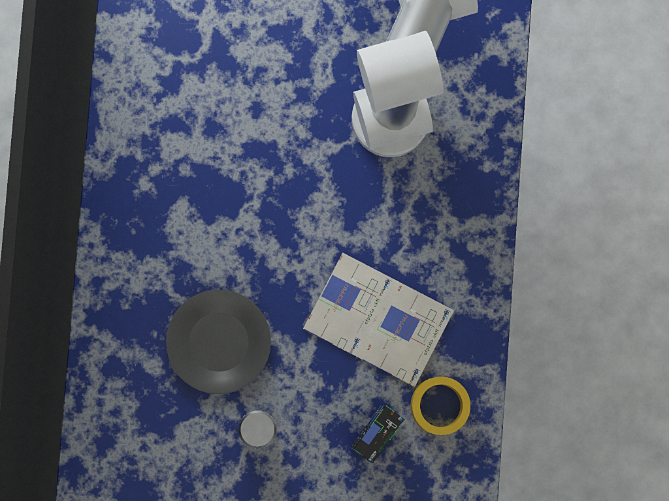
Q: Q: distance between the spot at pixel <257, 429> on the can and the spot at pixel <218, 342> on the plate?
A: 21 cm
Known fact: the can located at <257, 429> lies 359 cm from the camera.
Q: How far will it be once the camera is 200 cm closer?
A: 159 cm
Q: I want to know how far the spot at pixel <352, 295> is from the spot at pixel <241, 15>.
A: 55 cm
